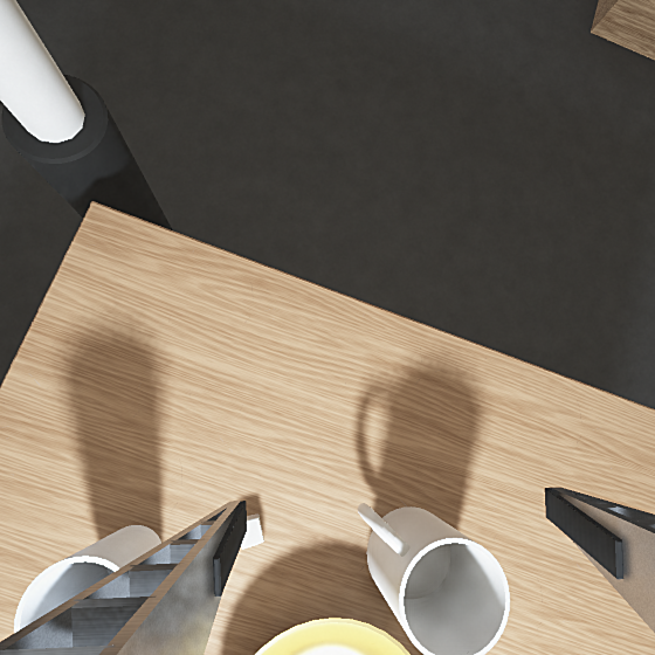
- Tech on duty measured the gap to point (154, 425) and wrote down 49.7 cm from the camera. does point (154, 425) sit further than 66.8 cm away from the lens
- no
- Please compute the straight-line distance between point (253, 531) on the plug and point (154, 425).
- 15.8 cm
